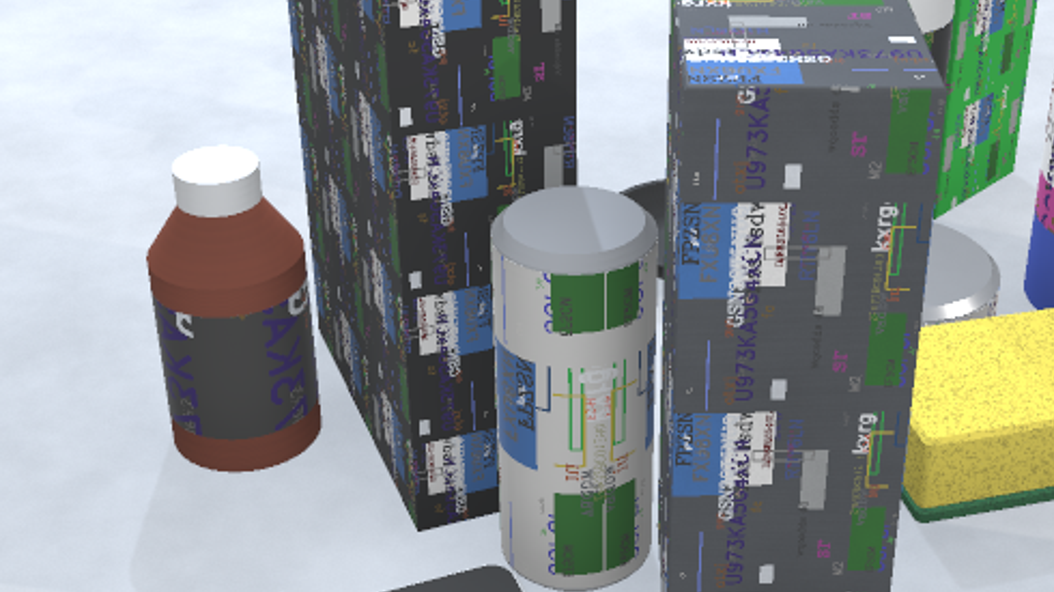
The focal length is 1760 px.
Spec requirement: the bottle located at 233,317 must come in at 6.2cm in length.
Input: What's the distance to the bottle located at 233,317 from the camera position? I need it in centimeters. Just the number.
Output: 62.4
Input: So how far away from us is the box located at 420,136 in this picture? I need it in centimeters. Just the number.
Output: 55.3
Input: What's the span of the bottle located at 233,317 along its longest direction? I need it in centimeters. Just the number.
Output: 12.2
